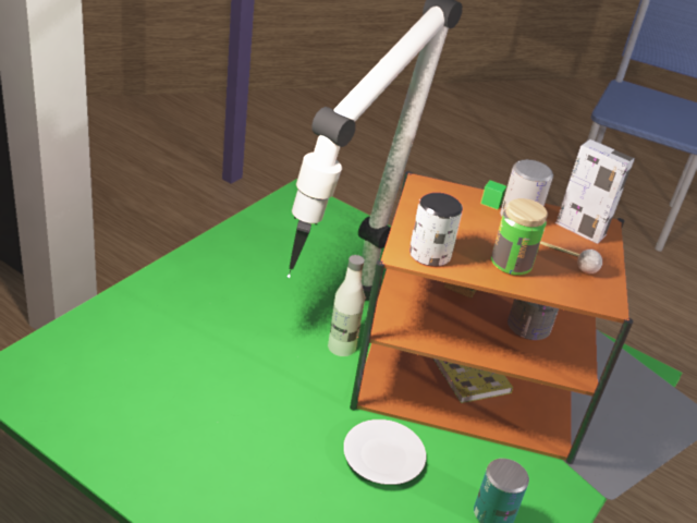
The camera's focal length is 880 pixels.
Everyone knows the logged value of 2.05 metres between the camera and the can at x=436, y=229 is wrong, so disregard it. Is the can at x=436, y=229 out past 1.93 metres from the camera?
No

